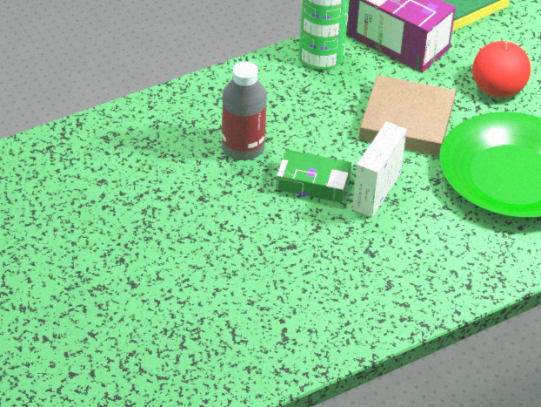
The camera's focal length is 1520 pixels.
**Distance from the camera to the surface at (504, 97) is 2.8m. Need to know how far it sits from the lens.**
2.8m

